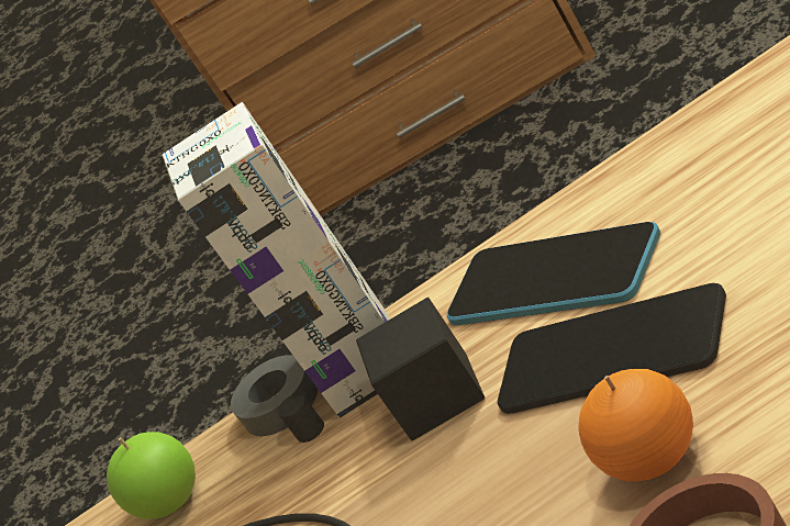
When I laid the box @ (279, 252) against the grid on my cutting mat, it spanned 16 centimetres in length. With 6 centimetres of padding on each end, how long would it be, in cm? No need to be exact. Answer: 28 centimetres
